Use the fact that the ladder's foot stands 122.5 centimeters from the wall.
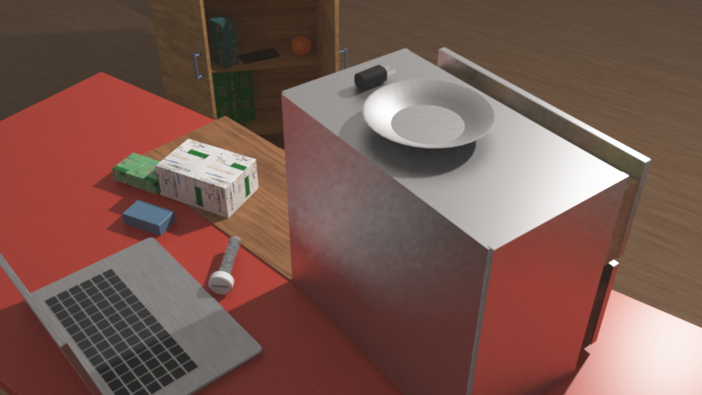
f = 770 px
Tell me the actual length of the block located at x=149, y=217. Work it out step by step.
Distance from the camera: about 132.9 cm
Edge pixels: (126, 209), (171, 224)
Size in pixels = sqrt((171 - 126)^2 + (224 - 209)^2) = 47 px
Physical size = distance from the camera * size in pixels / focal length = 132.9 * 47 / 770 = 8.1 cm
